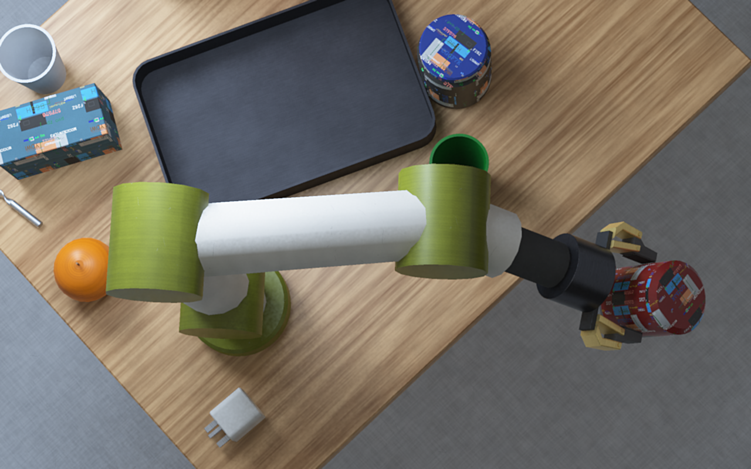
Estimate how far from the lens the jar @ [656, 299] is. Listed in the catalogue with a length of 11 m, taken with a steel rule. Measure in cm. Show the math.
11 m can't be right, so I'll go by the picture.
True size ≈ 10.6 cm
Endpoints: (602, 303), (705, 295)
Apparent size = √((705 - 602)² + (303 - 295)²) = 103 px
Focal length ≈ 1720 px
Depth = focal length × true size / apparent size = 1720 × 10.6 / 103 = 177.0 cm
